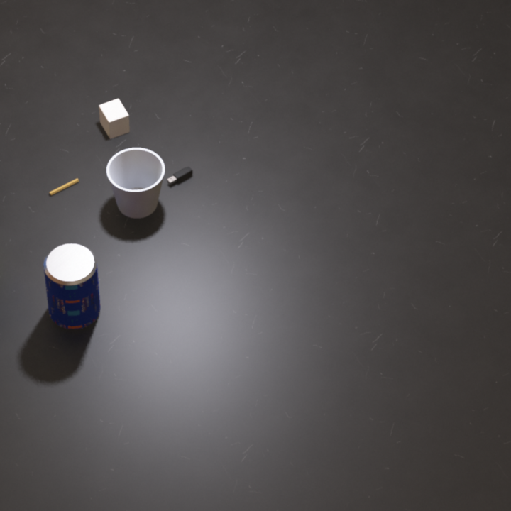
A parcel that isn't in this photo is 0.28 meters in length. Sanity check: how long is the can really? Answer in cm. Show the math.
Depth: about 298.7 cm
Edges: (68, 243), (75, 328)
Size in the image = sqrt((75 - 68)^2 + (328 - 243)^2) = 85 px
Focal length: about 2130 px
Real size = depth * size in the image / focal length = 298.7 * 85 / 2130 = 11.9 cm
